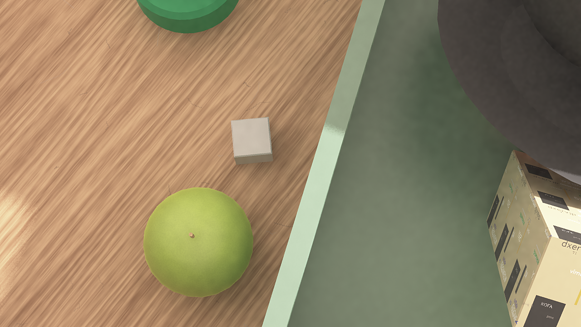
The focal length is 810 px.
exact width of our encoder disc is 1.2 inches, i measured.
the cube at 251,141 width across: 1 inch.
